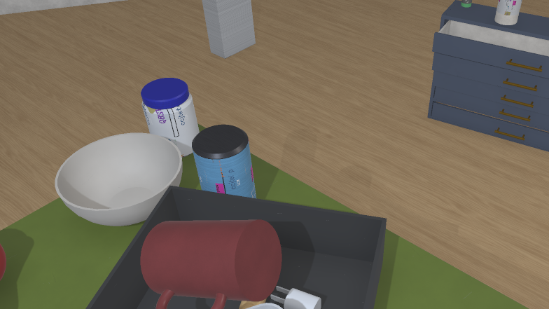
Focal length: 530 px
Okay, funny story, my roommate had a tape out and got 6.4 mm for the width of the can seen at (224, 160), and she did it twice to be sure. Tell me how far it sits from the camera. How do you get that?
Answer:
6.4 mm can't be right, so I'll go by the picture.
Physical size: about 6.4 cm
Edge pixels: (196, 166), (251, 159)
Size in the image = sqrt((251 - 196)^2 + (166 - 159)^2) = 55 px
Depth = focal length * physical size / size in the image = 530 * 6.4 / 55 = 61.7 cm
